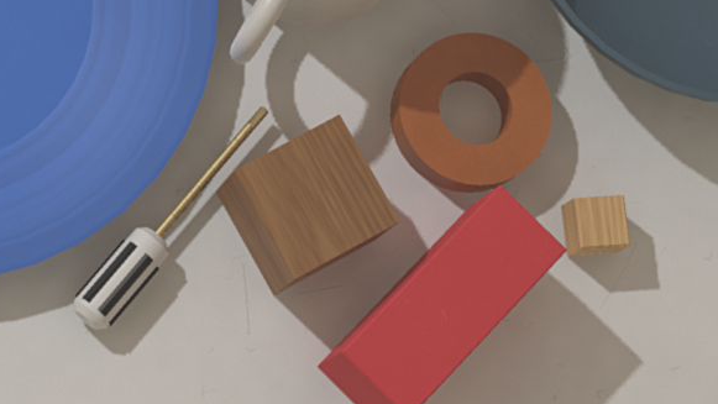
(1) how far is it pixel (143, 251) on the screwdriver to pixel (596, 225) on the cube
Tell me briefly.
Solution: Roughly 0.194 m.
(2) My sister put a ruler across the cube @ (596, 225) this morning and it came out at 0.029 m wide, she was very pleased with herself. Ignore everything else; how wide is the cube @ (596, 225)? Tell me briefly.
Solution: 0.029 m wide.
